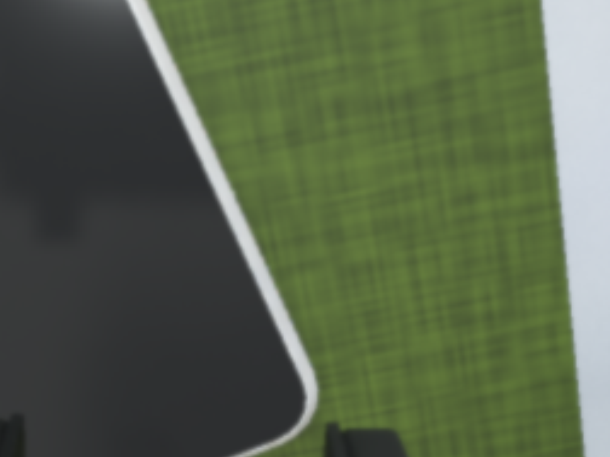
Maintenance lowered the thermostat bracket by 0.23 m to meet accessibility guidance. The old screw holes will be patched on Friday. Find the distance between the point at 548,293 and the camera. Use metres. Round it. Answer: That's 0.18 m.
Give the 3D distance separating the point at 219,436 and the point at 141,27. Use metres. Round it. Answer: Close to 0.07 m.
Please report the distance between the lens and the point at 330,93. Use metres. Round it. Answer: Roughly 0.17 m from the viewpoint.
